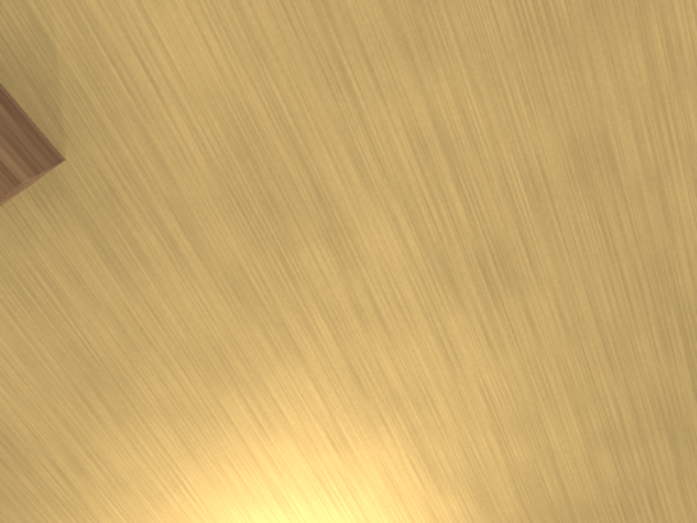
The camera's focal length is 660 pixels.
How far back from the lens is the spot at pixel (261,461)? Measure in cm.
19.2 centimetres
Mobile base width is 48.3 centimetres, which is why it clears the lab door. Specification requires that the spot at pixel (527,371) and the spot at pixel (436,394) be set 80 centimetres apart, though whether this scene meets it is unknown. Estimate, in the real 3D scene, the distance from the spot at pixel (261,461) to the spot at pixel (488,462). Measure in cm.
6.6 centimetres
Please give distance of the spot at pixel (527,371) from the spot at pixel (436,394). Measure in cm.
2.5 centimetres
